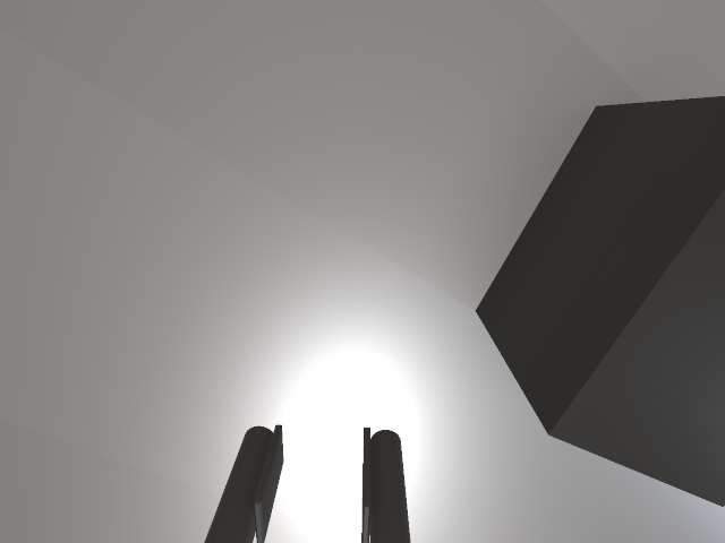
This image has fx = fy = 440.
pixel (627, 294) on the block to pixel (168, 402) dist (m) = 0.193
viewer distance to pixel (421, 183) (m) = 0.176
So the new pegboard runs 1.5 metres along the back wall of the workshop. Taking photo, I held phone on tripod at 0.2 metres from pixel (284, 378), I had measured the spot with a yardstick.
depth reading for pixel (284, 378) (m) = 0.2
